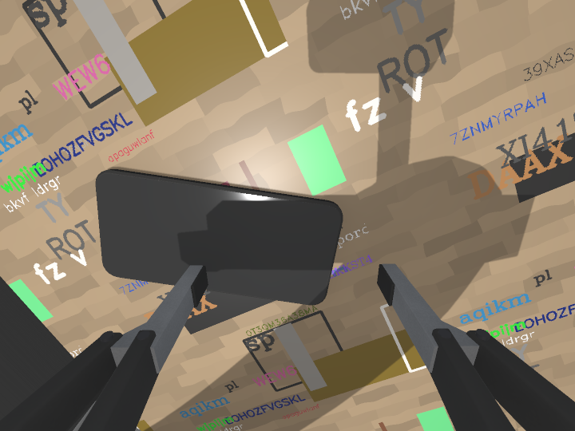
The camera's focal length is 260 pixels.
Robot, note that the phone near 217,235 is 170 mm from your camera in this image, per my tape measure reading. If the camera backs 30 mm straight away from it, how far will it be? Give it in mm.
200
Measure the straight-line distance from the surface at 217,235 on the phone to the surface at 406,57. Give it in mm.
152
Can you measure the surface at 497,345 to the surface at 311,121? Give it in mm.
136
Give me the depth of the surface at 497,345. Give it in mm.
99
